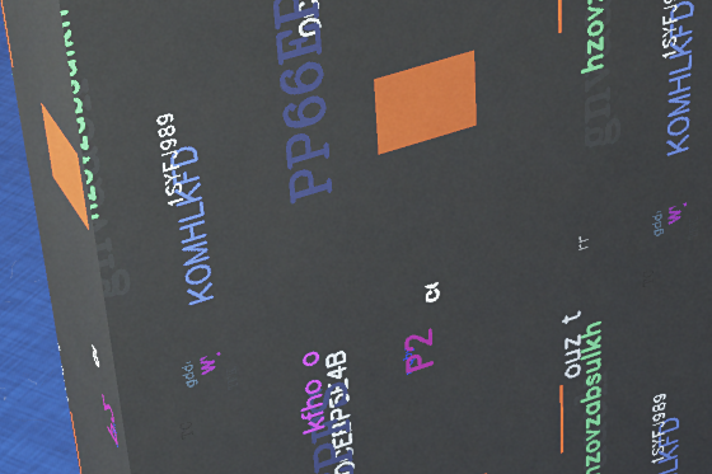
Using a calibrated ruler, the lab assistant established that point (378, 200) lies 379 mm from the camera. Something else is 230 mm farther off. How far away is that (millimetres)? 609 mm
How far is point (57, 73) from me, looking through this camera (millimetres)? 349 mm
